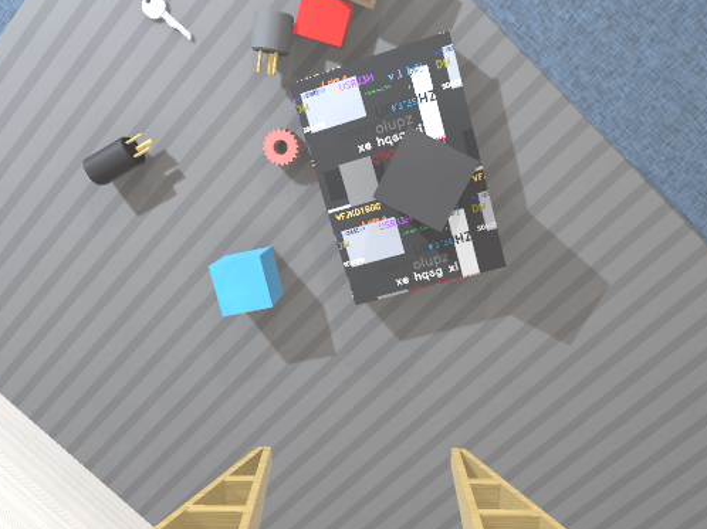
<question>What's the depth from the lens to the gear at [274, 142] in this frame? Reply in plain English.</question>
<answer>About 49cm.</answer>
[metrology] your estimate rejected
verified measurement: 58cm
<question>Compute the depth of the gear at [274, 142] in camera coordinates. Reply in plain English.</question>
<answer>The depth is 58cm.</answer>
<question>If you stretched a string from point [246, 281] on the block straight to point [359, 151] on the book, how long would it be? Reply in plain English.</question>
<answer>I get 17cm.</answer>
